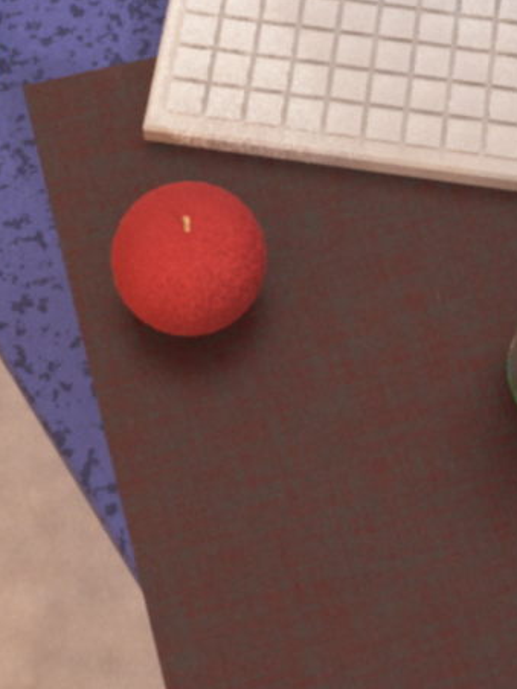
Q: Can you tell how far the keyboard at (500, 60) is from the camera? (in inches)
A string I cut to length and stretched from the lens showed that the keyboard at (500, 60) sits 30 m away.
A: Roughly 30 in. The 30 m figure must have the wrong number or unit.
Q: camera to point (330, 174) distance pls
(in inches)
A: 30 in
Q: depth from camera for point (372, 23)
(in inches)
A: 30 in
